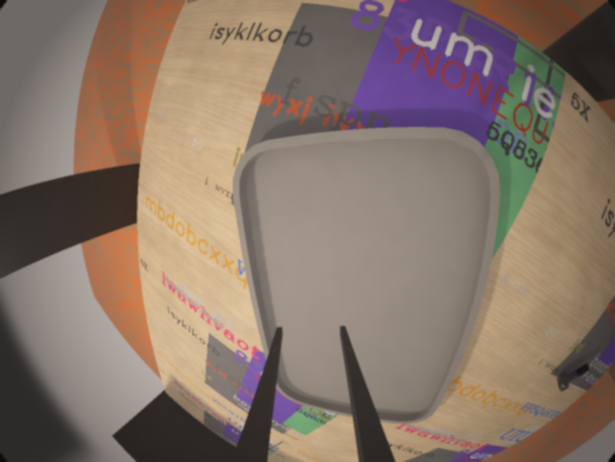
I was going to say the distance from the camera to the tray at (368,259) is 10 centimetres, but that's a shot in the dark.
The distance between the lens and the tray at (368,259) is 17 centimetres.
